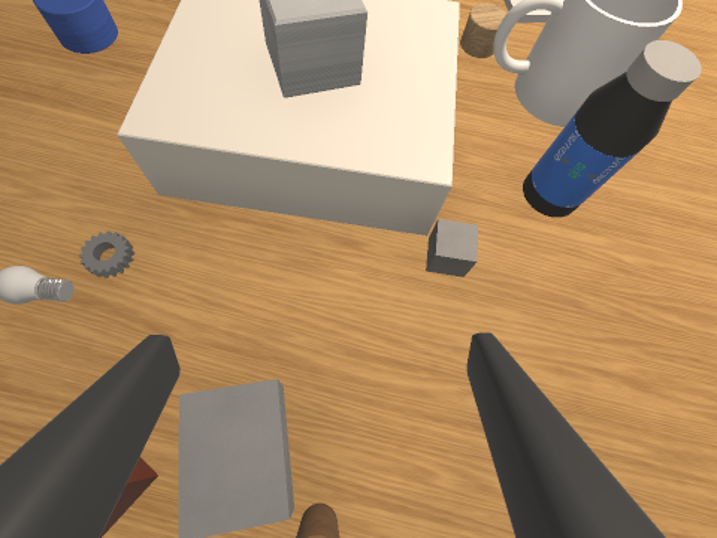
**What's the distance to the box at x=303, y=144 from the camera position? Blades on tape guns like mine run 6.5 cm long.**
23.6 cm.

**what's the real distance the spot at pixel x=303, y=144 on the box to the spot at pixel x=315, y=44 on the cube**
5.4 cm.

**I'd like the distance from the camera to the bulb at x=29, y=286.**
23.6 cm.

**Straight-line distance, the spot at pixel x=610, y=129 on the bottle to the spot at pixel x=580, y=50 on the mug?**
9.8 cm.

